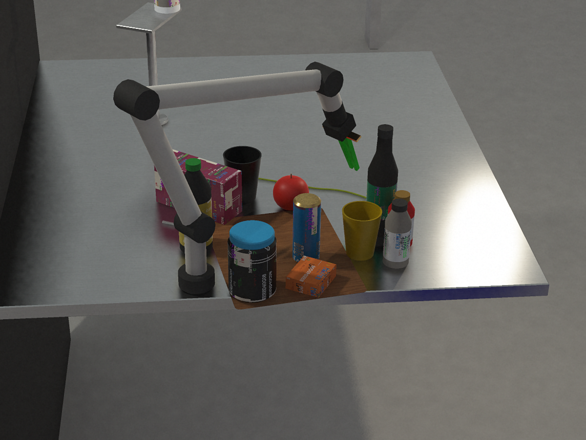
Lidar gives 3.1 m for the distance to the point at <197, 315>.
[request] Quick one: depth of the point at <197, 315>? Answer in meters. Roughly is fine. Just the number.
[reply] 3.1
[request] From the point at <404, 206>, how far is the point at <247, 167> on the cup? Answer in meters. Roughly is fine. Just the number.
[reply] 0.3
